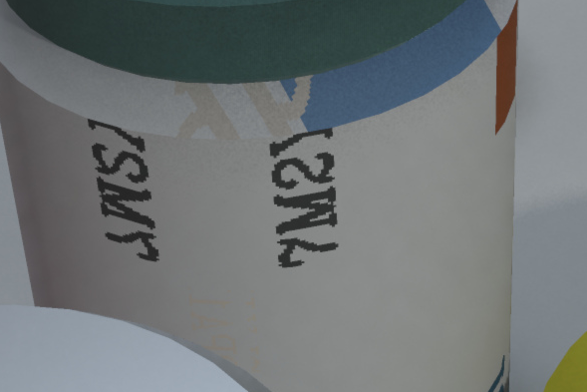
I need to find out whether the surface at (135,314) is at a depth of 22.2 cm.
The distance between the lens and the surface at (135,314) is 26.8 cm.
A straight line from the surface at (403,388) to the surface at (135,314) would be 4.1 cm long.
